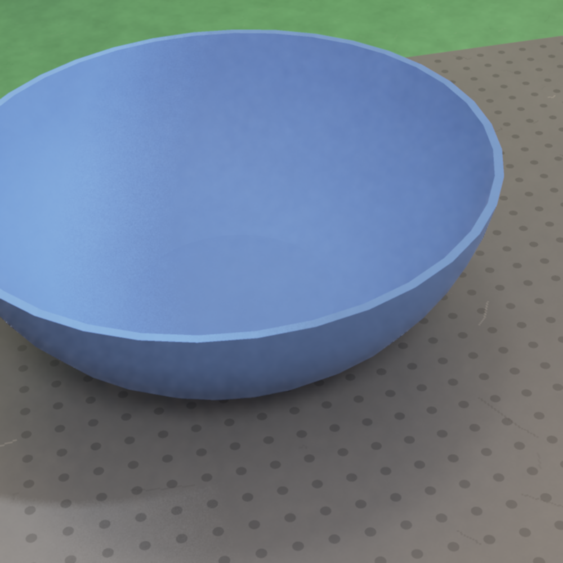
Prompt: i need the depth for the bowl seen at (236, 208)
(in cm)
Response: The scene depth at the bowl seen at (236, 208) is 47.4 cm.

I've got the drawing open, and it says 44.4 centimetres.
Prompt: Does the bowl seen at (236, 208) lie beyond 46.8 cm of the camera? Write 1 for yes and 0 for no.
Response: 0

